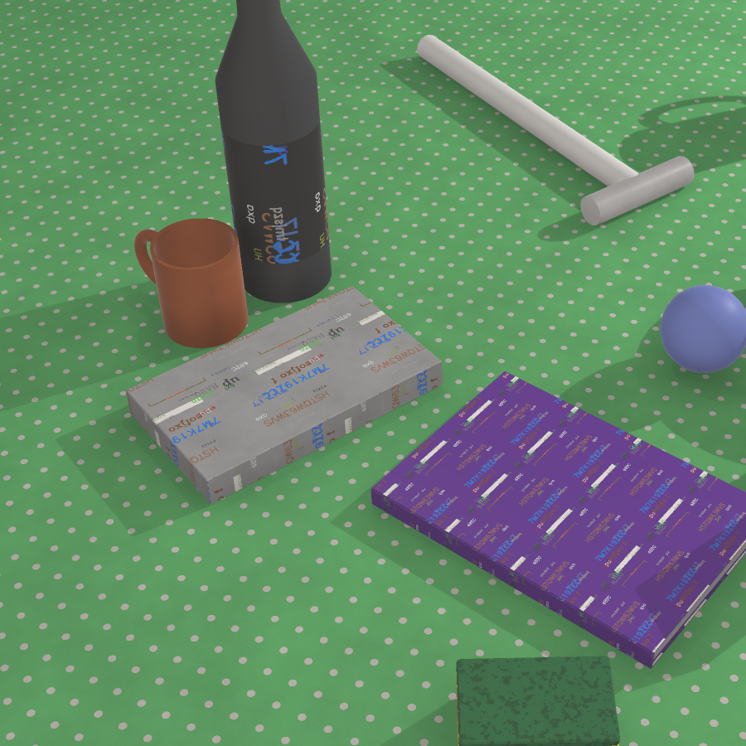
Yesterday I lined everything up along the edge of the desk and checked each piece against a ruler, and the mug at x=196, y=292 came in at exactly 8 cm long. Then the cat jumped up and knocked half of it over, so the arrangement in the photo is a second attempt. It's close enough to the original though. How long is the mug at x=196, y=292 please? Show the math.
Real size ~ 8.0 cm (as stated)
No estimate is needed, so the answer is 8.0 cm.
